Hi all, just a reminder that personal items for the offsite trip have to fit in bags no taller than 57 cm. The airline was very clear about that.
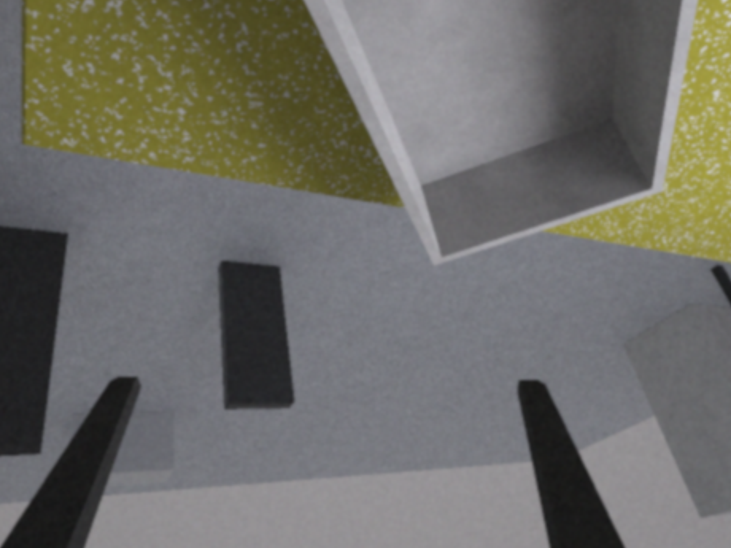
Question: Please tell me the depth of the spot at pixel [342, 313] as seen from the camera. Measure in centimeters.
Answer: 243.9

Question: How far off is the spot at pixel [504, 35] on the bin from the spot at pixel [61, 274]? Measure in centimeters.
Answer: 160.9

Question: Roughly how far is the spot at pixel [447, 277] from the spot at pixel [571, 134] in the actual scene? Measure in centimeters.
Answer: 193.7

